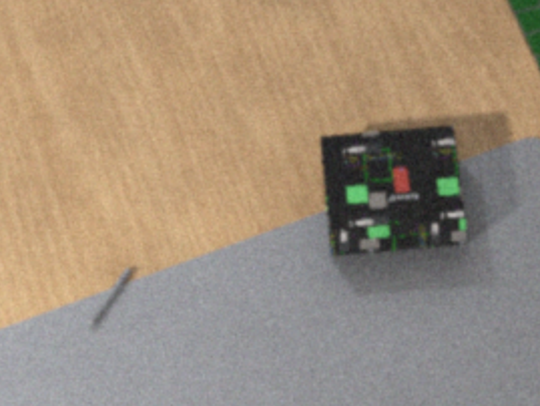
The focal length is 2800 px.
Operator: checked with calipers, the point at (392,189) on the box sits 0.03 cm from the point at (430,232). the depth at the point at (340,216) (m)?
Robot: It's 1.66 meters away.
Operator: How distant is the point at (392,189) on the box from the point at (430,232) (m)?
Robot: It looks closer to 0.03 meters, so I'd double-check that 0.03 cm.
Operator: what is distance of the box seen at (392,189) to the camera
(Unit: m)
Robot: I'd estimate 1.67 meters.
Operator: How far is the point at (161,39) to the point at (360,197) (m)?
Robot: Somewhere around 0.2 meters.
